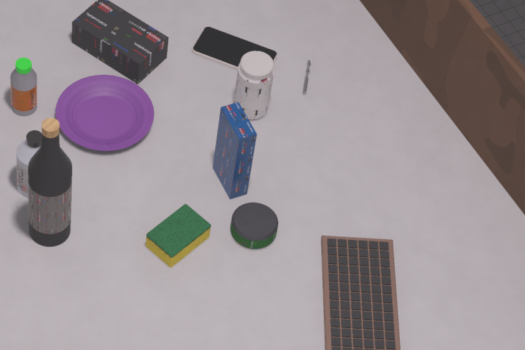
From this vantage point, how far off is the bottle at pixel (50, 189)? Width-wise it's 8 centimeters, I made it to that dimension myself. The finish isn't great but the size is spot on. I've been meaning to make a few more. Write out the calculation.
True size = 8.0 cm (given)
Edges: (28, 182), (71, 182)
Apparent size = 71 − 28 = 43 px
Focal length ≈ 1630 px
Distance = focal length × true size / apparent size = 1630 × 8.0 / 43 = 303.3 cm
